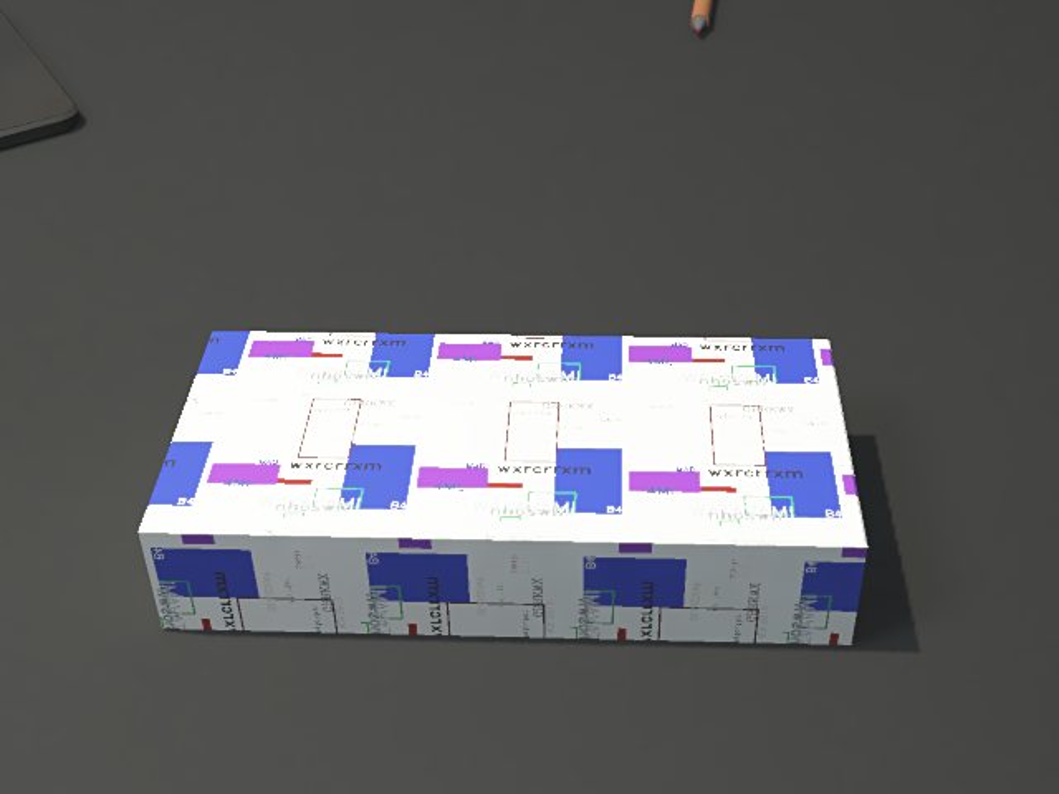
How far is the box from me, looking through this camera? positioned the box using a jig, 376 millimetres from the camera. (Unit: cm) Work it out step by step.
Depth = 37.6 cm (as stated)
No estimate is needed, so the answer is 37.6 cm.
